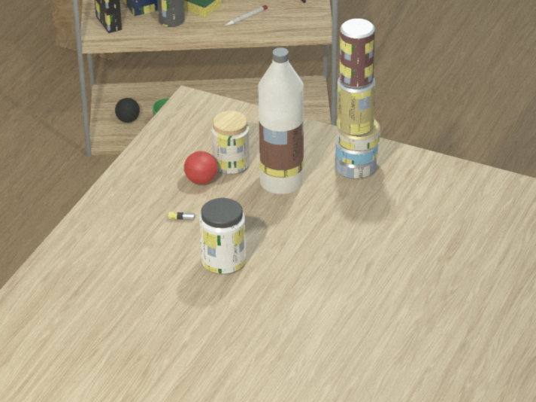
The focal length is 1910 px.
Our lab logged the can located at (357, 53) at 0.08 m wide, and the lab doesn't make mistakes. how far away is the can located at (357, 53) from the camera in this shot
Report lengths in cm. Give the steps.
Real size: about 8.0 cm (your figure)
Edge pixels: (339, 52), (373, 53)
Size in pixels = sqrt((373 - 339)^2 + (53 - 52)^2) = 34 px
Distance from the camera = focal length * real size / size in pixels = 1910 * 8.0 / 34 = 449.4 cm
